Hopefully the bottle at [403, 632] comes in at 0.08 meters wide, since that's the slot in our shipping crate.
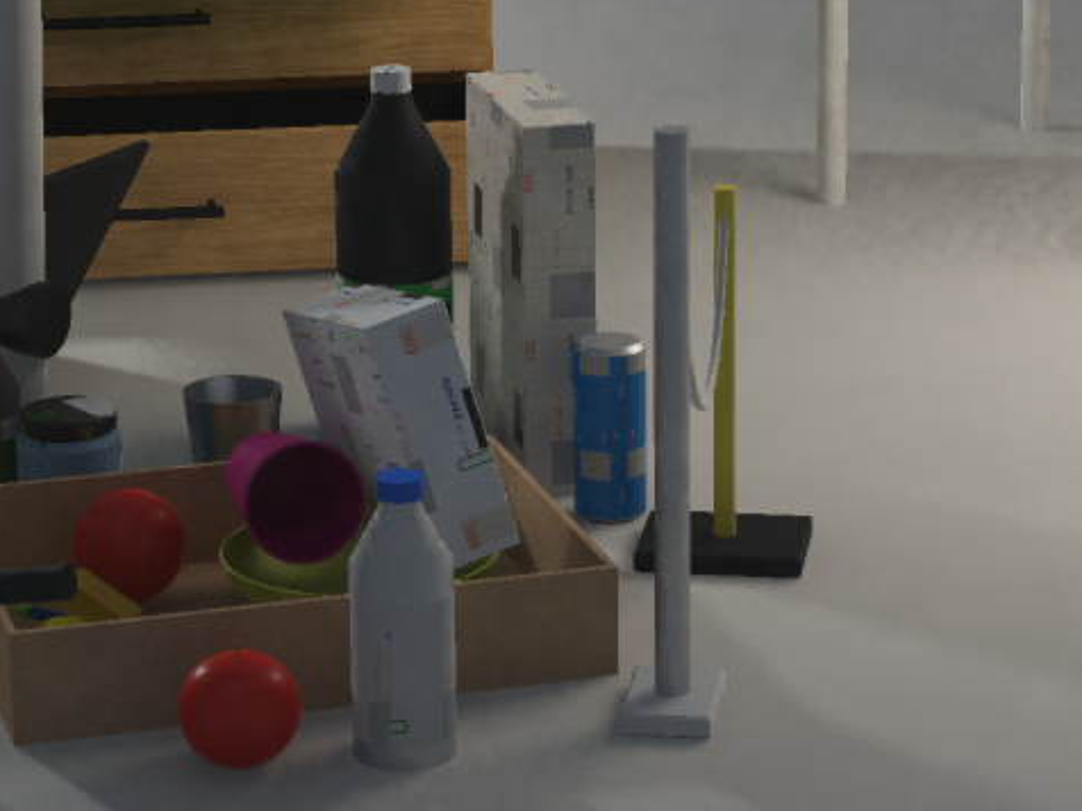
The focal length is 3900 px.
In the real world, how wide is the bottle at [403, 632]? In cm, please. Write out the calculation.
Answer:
Depth: about 240.2 cm
Edge pixels: (352, 621), (454, 619)
Size in pixels = sqrt((454 - 352)^2 + (621 - 619)^2) = 102 px
Real size = depth * size in pixels / focal length = 240.2 * 102 / 3900 = 6.3 cm
